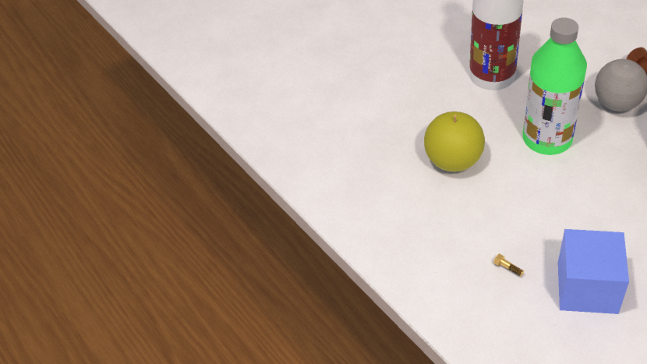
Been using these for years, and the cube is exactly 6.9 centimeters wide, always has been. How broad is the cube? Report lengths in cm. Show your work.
Physical span = 6.9 cm (your figure)
There's nothing to calculate: the width is 6.9 cm.
